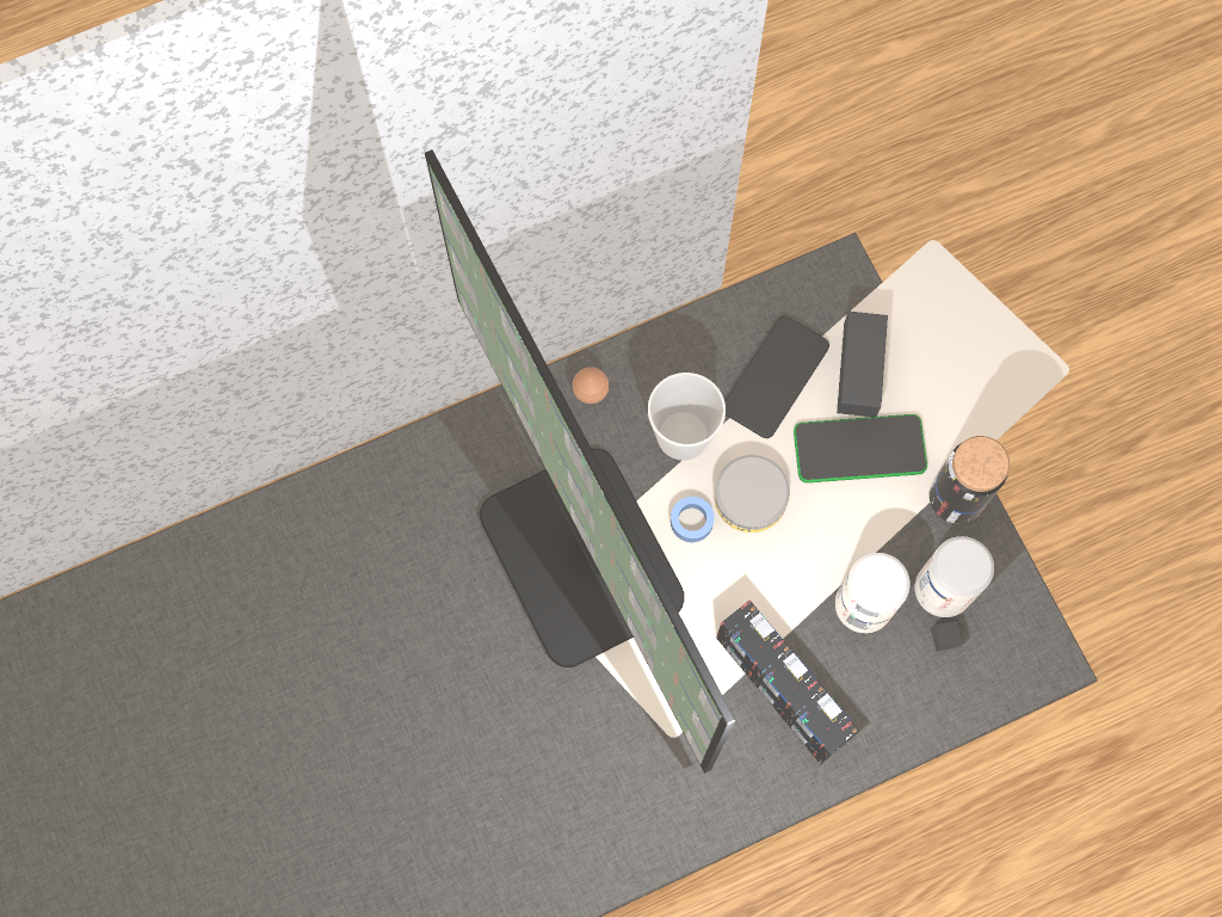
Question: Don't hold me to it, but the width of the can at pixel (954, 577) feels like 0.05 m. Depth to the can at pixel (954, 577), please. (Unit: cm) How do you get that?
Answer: True size ≈ 6.5 cm
Endpoints: (932, 555), (976, 599)
Apparent size = sqrt((976 - 932)^2 + (599 - 555)^2) = 62 px
Focal length ≈ 1730 px
Depth = focal length * true size / apparent size = 1730 * 6.5 / 62 = 181.4 cm
